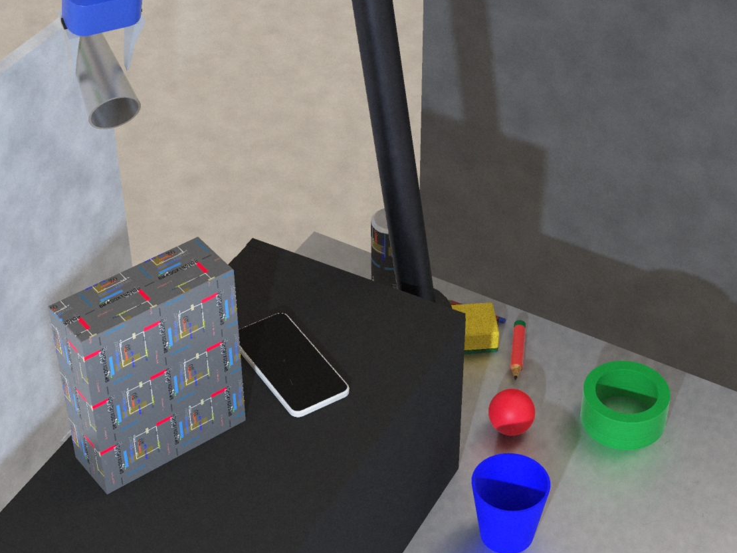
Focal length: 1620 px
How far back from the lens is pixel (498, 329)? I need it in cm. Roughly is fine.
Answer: 206 centimeters
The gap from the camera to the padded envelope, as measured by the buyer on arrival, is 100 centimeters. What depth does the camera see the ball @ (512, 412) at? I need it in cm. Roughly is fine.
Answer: 193 centimeters
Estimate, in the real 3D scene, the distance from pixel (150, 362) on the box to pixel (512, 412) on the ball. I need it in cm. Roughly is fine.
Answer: 56 centimeters
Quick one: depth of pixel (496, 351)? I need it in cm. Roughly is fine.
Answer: 208 centimeters
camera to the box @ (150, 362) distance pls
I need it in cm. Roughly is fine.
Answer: 152 centimeters
